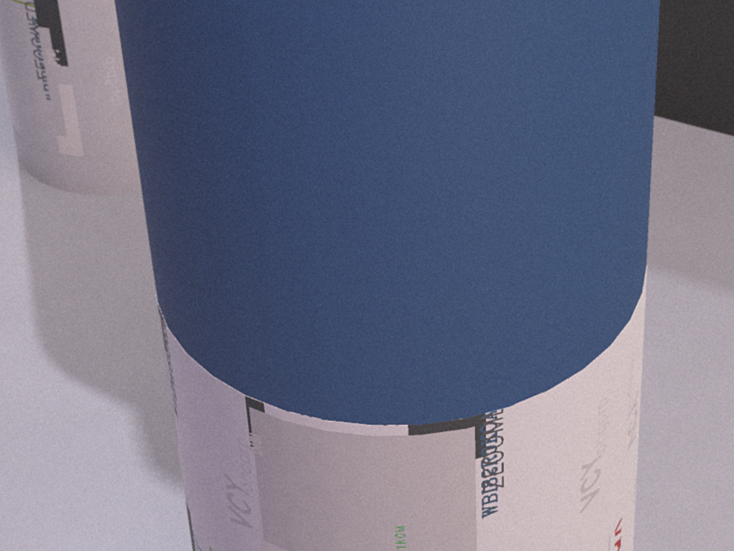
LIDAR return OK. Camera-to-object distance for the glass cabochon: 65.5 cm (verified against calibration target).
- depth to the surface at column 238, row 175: 31 cm
